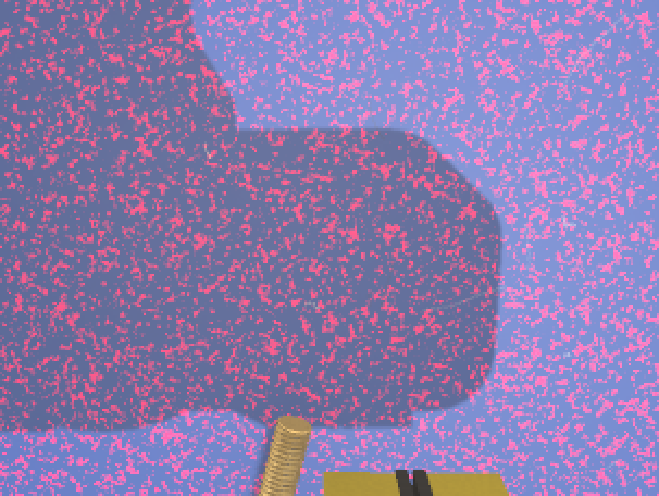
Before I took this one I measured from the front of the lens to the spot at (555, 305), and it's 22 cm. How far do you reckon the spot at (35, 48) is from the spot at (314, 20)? around 6.3 cm
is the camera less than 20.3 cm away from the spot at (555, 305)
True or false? false
